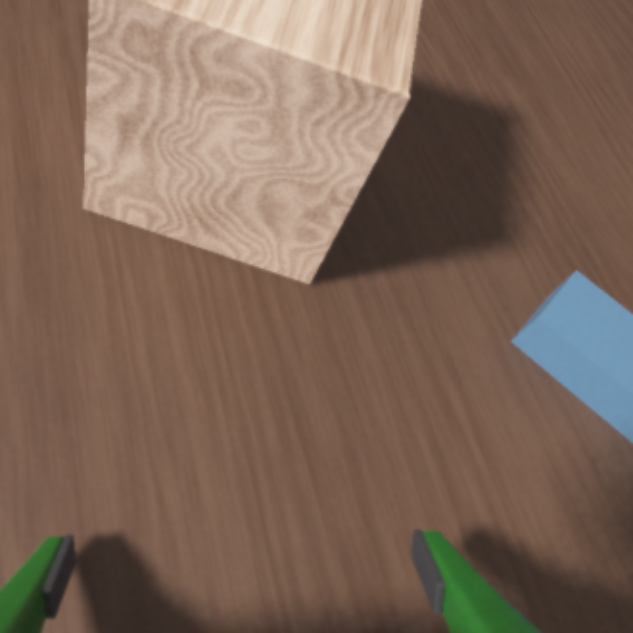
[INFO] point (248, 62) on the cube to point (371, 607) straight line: 10 cm
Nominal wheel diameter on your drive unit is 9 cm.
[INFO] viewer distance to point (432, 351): 17 cm
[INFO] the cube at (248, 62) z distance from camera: 12 cm
